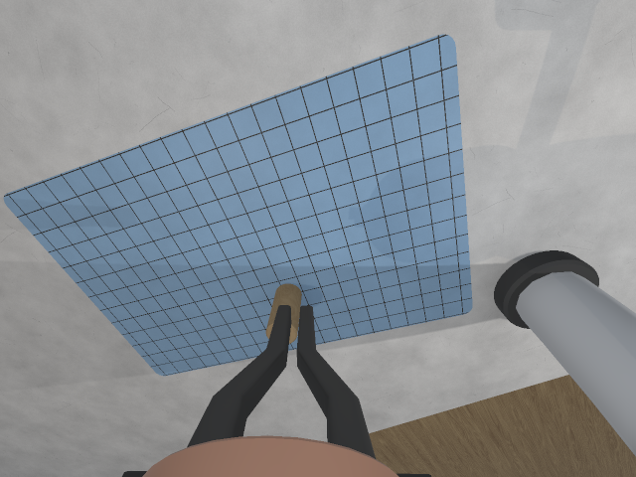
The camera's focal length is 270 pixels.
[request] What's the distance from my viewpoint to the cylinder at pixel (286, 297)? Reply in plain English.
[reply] The distance from the camera to the cylinder at pixel (286, 297) is 0.27 m.
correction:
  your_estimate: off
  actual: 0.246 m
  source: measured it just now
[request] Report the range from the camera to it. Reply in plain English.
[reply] In camera coordinates, the cylinder at pixel (286, 297) has a depth of 0.246 m.
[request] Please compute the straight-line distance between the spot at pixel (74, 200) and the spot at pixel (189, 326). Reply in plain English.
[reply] In the real scene, the spot at pixel (74, 200) and the spot at pixel (189, 326) are separated by 0.161 m, point to point.
